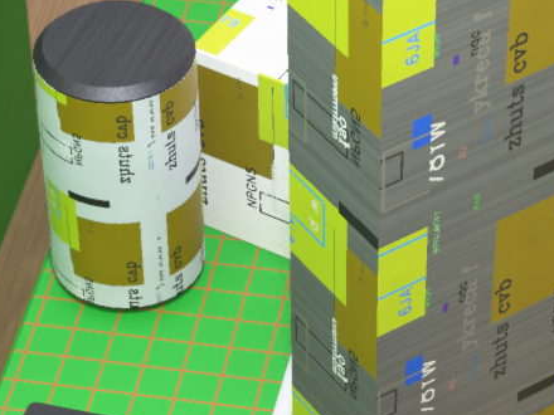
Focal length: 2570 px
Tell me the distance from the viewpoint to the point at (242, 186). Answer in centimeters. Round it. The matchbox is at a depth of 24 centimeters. 112
